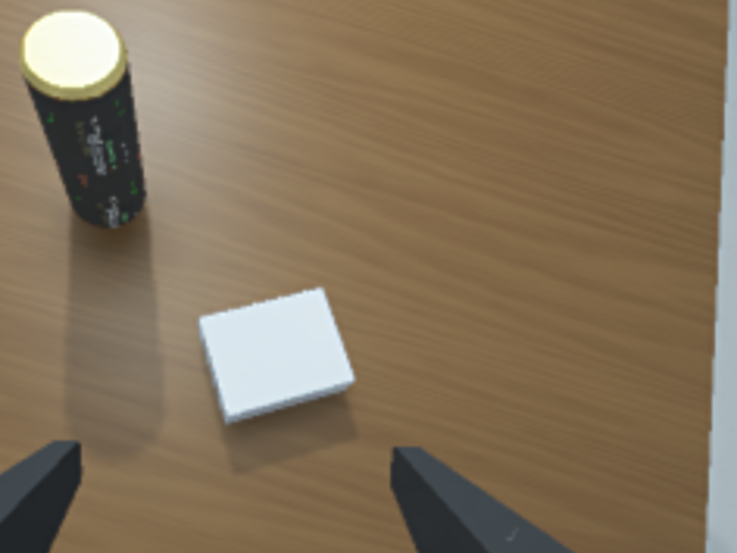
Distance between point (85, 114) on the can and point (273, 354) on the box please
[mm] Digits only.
170
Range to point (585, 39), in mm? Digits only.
583
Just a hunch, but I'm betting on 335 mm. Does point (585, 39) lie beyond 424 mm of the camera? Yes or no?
yes
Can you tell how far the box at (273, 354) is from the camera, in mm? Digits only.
357
